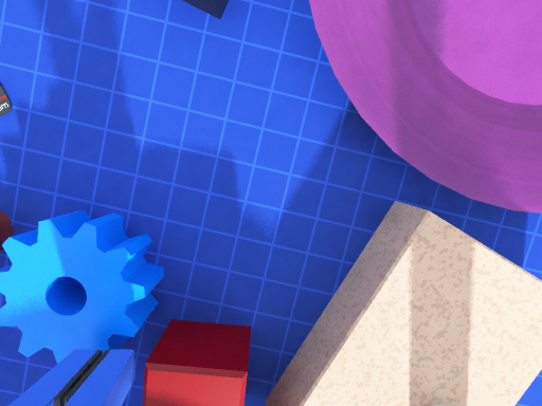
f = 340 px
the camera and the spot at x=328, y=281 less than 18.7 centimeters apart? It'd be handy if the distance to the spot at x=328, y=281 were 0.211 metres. Yes.
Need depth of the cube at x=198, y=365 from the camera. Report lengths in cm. 10.9 centimeters.
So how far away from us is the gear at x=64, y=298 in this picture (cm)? 12.3 centimeters.
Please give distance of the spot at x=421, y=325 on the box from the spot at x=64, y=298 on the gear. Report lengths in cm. 12.6 centimeters.
